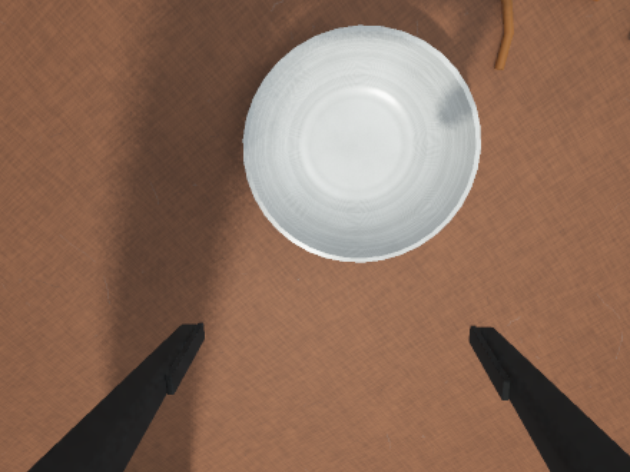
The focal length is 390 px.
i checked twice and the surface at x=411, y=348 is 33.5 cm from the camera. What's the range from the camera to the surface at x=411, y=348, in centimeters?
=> 33.5
